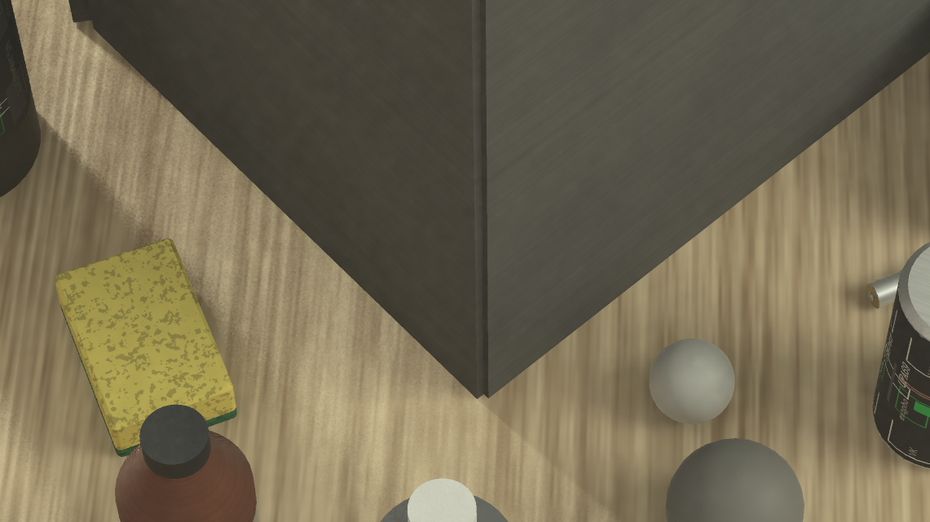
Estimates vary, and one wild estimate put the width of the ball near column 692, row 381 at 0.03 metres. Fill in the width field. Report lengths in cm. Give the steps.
Distance from the camera ~ 143.5 cm
Edge pixels: (654, 400), (729, 362)
Span in the image = sqrt((729 - 654)**2 + (400 - 362)**2) = 84 px
Focal length ~ 2900 px
True span = distance from the camera * span in the image / focal length = 143.5 * 84 / 2900 = 4.2 cm
